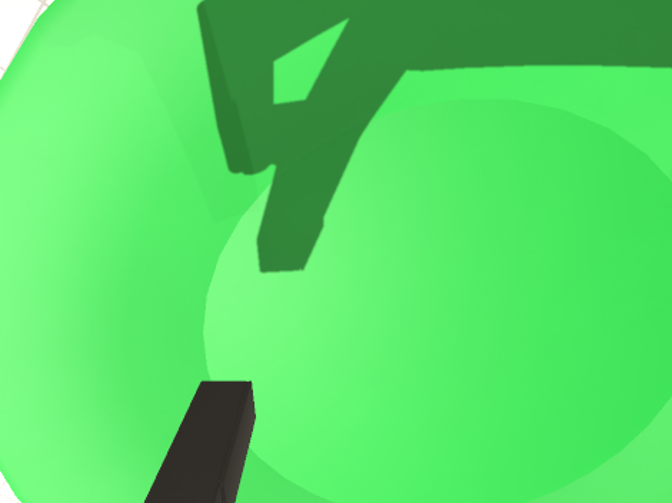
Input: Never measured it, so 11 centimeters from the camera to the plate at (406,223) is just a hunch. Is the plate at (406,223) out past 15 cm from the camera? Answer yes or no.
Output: no
